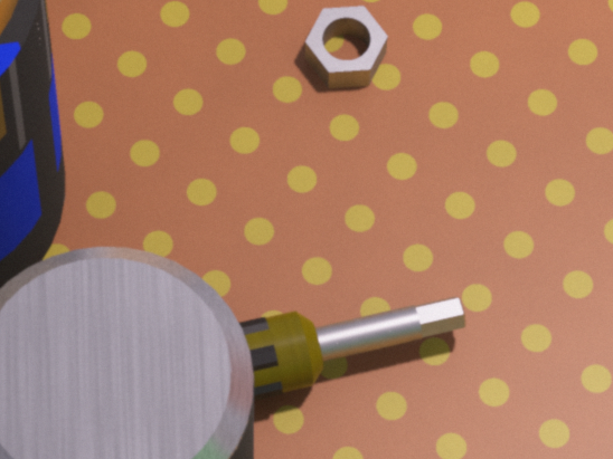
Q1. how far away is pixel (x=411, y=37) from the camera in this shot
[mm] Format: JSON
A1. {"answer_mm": 820}

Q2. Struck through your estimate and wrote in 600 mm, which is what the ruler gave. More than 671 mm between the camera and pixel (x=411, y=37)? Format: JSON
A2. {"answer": false}

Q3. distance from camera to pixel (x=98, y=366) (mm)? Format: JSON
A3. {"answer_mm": 470}

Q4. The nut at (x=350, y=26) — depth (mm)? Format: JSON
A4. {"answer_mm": 597}

